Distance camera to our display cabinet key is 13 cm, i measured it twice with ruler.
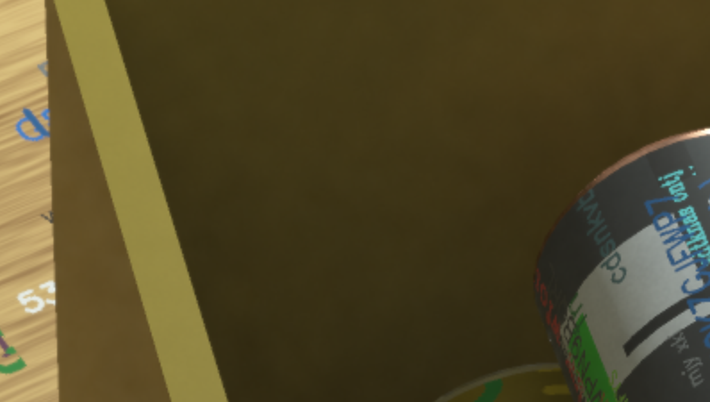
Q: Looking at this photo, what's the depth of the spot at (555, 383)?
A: 58.5 cm
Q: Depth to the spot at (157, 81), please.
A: 56.8 cm
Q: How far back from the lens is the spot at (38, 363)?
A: 66 cm
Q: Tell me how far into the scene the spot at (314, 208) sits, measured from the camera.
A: 59.7 cm
